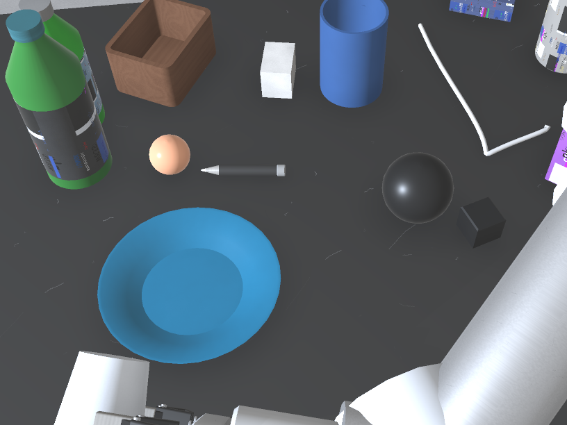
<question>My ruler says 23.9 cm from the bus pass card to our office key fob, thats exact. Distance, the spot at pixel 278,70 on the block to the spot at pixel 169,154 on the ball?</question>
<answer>Close to 16.4 cm.</answer>
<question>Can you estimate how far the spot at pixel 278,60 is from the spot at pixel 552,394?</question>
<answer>Just about 51.5 cm.</answer>
